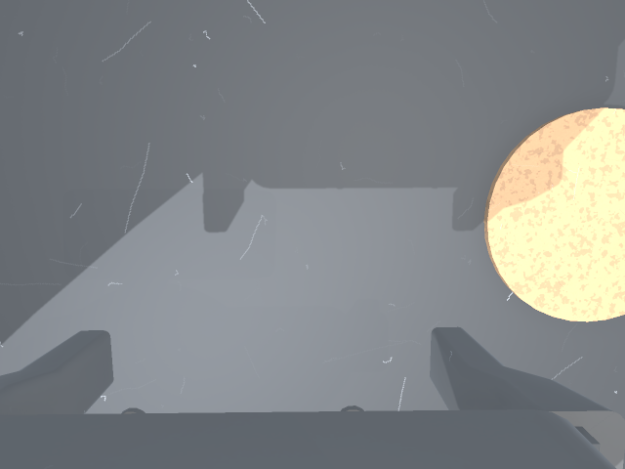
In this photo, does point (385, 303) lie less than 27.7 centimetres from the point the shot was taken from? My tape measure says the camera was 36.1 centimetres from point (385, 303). No.
